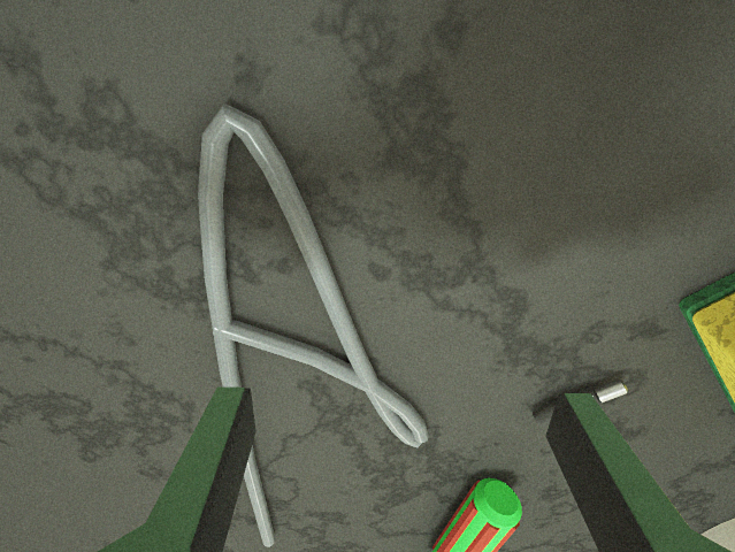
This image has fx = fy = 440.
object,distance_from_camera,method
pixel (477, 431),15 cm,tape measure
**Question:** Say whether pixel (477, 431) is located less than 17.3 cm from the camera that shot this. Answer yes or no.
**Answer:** yes

